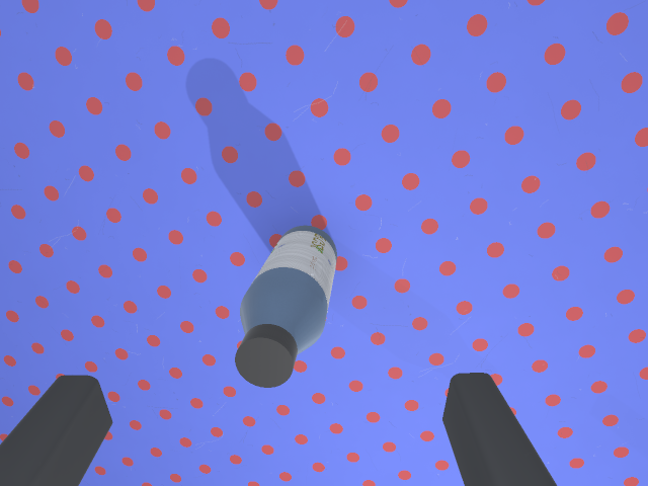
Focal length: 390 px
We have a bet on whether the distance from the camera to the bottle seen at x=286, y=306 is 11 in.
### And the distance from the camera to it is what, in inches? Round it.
~9 in.

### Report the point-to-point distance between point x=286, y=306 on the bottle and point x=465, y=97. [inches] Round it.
~8 in.

